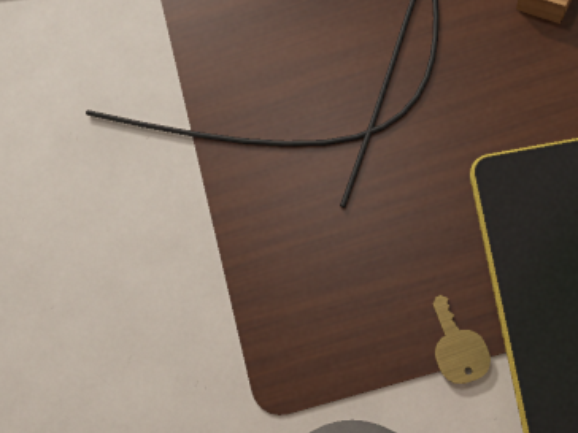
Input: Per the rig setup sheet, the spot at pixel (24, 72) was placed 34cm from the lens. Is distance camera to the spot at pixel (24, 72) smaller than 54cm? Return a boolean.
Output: true
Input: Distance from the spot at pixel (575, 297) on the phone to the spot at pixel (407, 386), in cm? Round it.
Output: 7
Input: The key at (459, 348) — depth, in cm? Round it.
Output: 25
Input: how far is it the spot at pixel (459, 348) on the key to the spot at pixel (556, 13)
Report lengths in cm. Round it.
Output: 15
